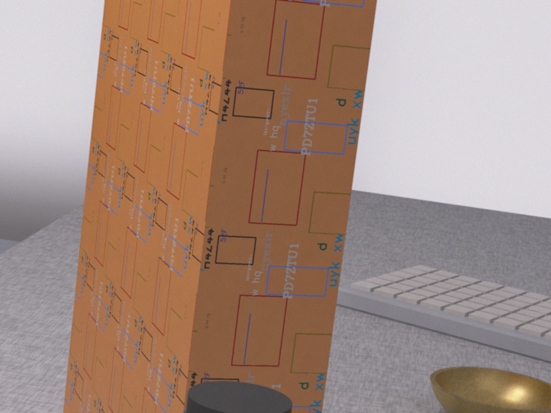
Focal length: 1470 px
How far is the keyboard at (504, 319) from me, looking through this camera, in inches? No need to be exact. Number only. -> 40
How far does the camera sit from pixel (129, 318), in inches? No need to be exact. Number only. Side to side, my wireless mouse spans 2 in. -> 24
